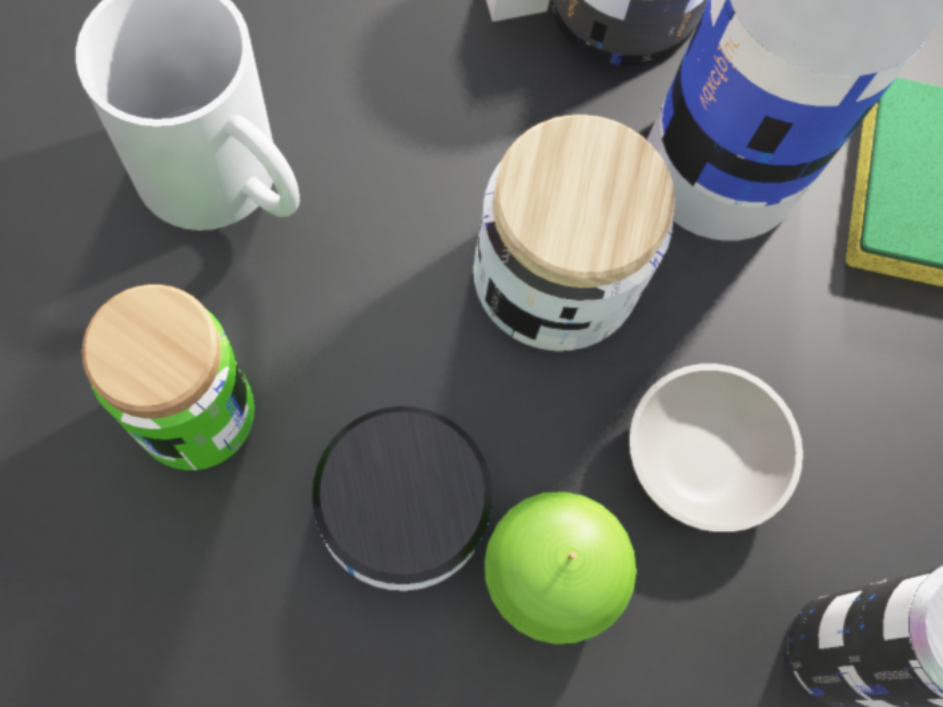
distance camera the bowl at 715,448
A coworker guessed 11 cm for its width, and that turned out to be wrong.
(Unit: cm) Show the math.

Real size ≈ 8.1 cm
Edges: (630, 447), (801, 447)
Size in pixels = 801 − 630 = 171 px
Focal length ≈ 1050 px
Distance = focal length × real size / size in pixels = 1050 × 8.1 / 171 = 49.7 cm
